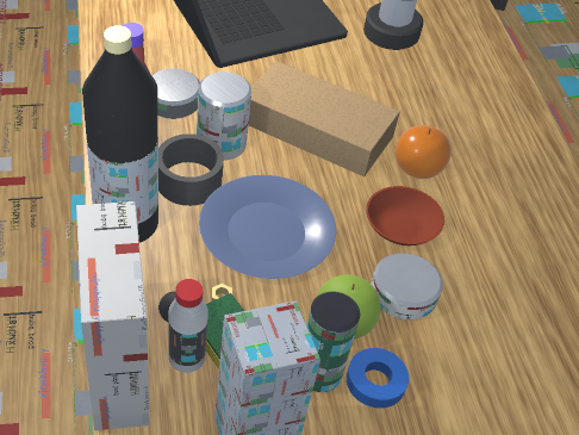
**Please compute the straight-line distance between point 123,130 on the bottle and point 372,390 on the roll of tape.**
41.4 centimetres

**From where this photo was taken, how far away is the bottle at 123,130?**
101.1 centimetres

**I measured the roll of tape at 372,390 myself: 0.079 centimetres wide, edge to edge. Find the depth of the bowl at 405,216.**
120.4 centimetres

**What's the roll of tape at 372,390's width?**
0.079 centimetres can't be right. It looks like about 6.9 centimetres.

